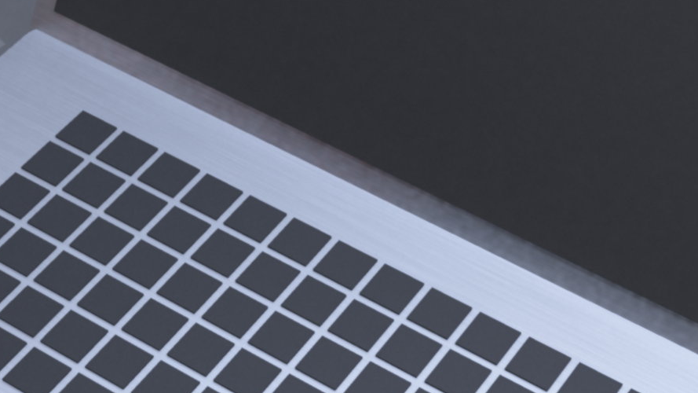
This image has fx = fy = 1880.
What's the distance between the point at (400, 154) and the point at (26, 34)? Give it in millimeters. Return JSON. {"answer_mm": 163}
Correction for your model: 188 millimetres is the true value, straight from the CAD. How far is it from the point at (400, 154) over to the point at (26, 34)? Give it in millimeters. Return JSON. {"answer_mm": 188}
